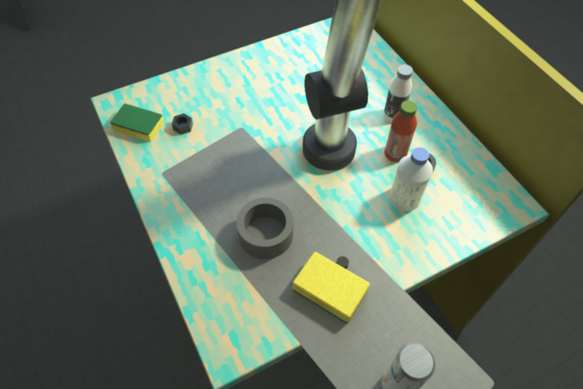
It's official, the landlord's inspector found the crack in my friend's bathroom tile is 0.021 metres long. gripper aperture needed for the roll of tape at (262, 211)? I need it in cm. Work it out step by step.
Distance from the camera ≈ 89.8 cm
Opposite edges: (237, 228), (293, 228)
Size in pixels = 293 − 237 = 56 px
Focal length ≈ 500 px
Physical size = distance from the camera × size in pixels / focal length = 89.8 × 56 / 500 = 10.1 cm
